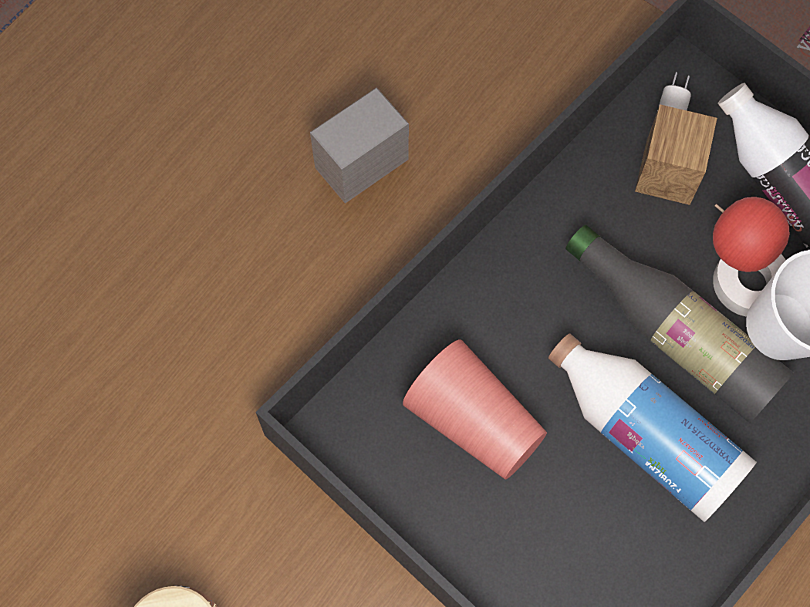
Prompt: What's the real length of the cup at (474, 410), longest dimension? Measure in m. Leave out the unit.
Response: 0.116

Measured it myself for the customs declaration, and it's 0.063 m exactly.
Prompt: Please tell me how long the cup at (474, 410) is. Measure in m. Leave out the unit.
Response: 0.063

